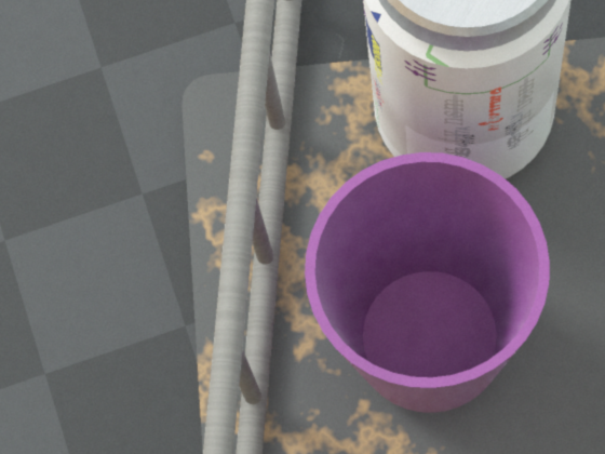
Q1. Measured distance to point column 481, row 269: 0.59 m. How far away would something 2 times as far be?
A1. 1.18 m

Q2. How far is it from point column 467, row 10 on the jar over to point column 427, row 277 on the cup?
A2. Approx. 0.124 m

